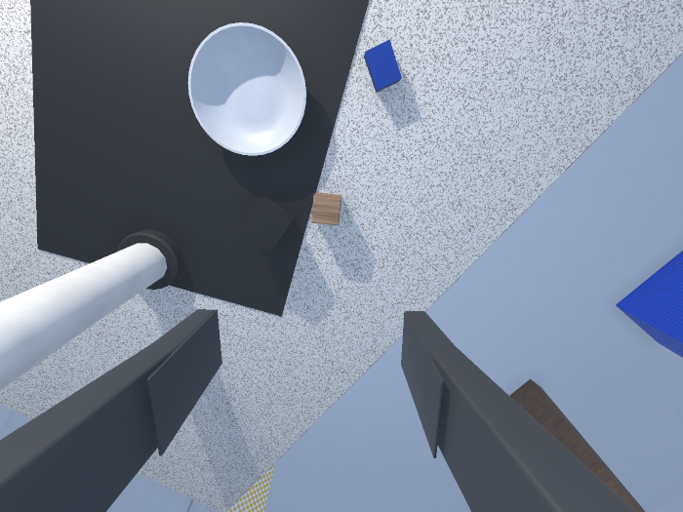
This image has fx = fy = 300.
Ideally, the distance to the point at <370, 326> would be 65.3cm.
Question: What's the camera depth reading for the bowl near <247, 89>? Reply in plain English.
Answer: Somewhere near 37.6cm.

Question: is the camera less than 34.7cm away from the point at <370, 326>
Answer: No.

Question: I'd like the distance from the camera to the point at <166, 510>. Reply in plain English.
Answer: I'd say 189.7cm.

